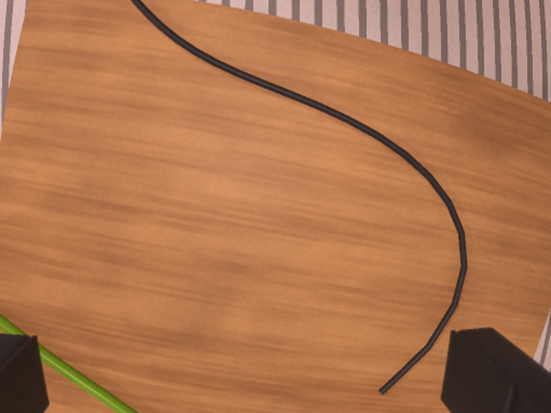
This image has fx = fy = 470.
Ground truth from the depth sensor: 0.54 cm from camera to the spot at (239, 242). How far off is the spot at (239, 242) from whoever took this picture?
I think there's been a mix-up: it looks like 19.6 cm, not 0.54 cm.
